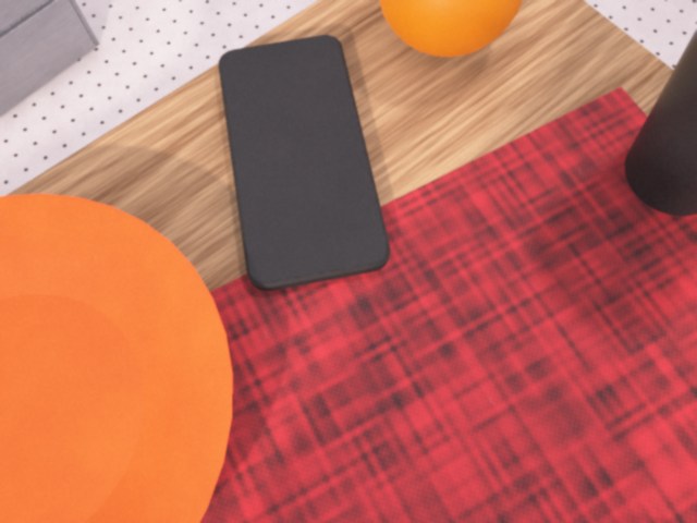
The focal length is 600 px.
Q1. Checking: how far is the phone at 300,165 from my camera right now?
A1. Seen from the camera, the phone at 300,165 lies at a depth of 11.9 in.

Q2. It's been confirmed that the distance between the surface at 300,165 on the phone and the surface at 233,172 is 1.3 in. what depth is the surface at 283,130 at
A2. The surface at 283,130 sits 11.9 in from the camera.

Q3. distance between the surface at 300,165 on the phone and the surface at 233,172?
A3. Straight-line distance, the surface at 300,165 on the phone to the surface at 233,172: 1.3 in.

